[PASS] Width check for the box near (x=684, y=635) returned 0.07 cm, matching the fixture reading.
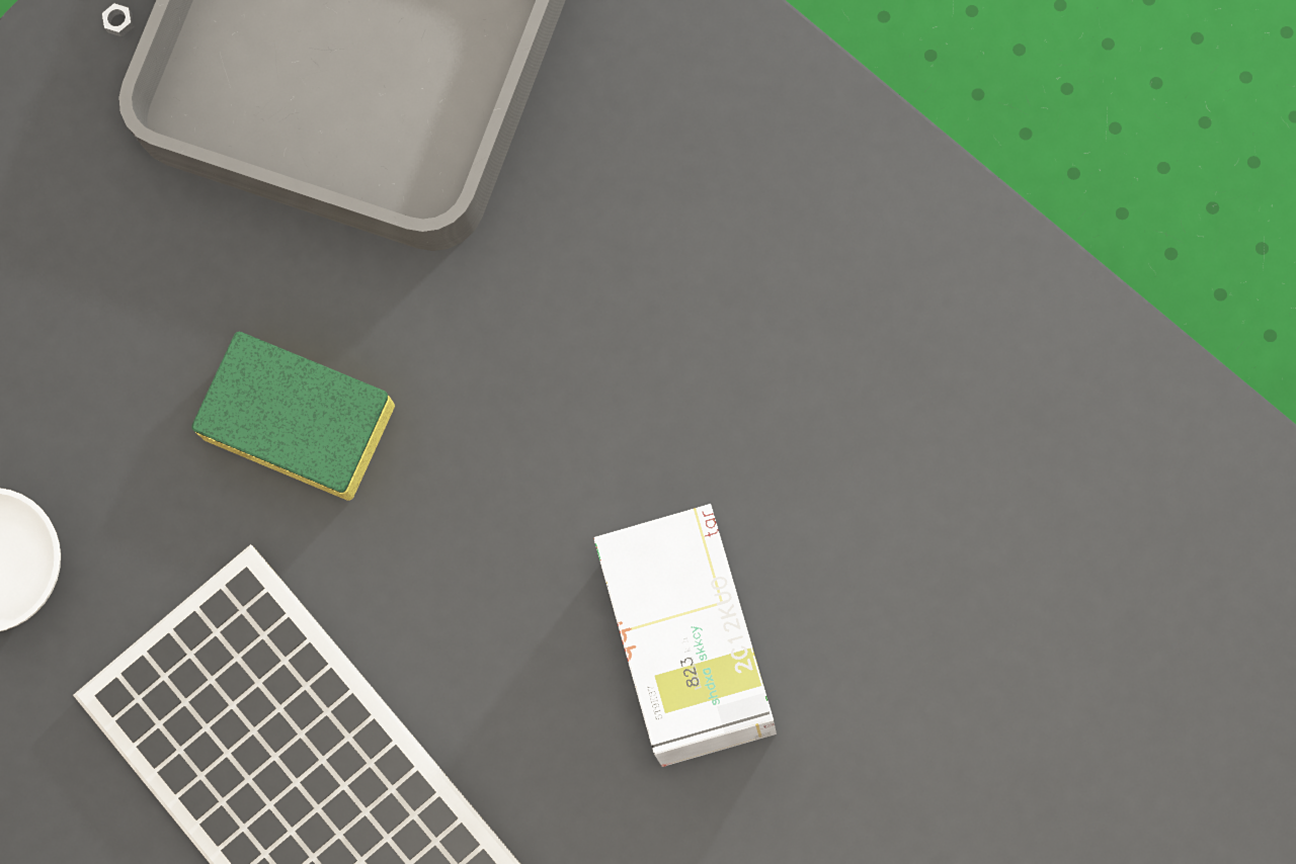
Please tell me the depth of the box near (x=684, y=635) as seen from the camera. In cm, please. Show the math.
0.07 cm can't be right, so I'll go by the picture.
Actual size ≈ 6.6 cm
Edge pixels: (626, 652), (743, 618)
Apparent size = √((743 − 626)² + (652 − 618)²) = 122 px
Focal length ≈ 2820 px
Distance = focal length × actual size / apparent size = 2820 × 6.6 / 122 = 152.6 cm
